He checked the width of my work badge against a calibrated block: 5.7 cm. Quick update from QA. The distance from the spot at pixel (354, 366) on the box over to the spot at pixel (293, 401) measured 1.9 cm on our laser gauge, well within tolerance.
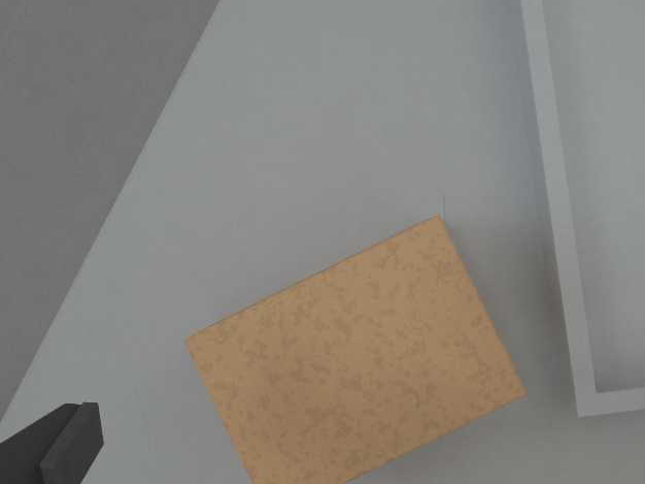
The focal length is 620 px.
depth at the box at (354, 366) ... 16.5 cm
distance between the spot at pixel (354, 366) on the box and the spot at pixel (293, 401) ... 1.9 cm
